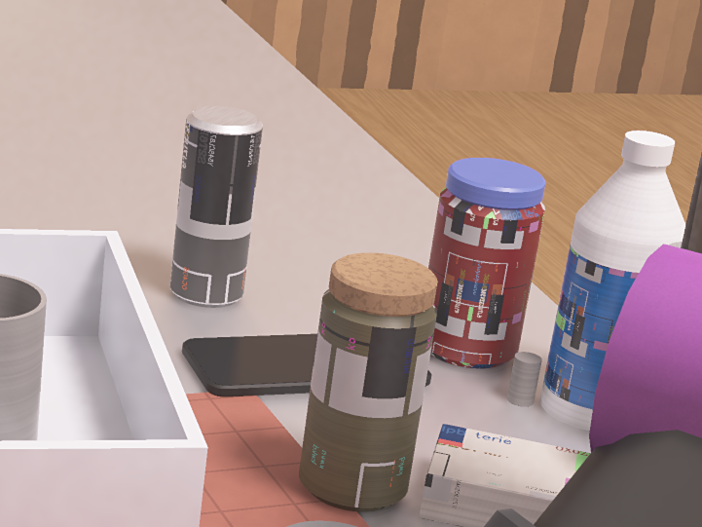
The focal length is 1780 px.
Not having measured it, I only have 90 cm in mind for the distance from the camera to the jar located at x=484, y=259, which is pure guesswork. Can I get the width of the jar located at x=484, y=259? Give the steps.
Depth ≈ 118.9 cm
Edge pixels: (431, 254), (532, 272)
Size in the image = sqrt((532 - 431)^2 + (272 - 254)^2) = 103 px
Actual size = depth * size in the image / focal length = 118.9 * 103 / 1780 = 6.9 cm
